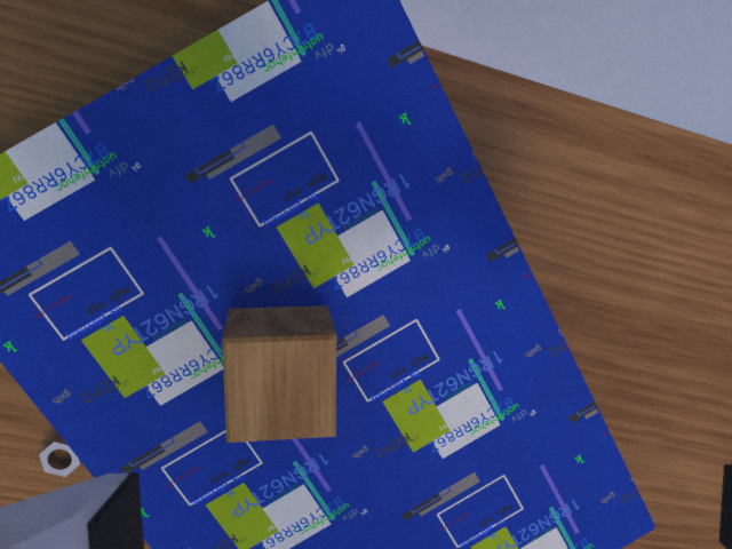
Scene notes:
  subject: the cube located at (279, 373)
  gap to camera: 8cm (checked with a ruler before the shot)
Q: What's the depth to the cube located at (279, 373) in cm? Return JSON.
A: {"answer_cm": 8}
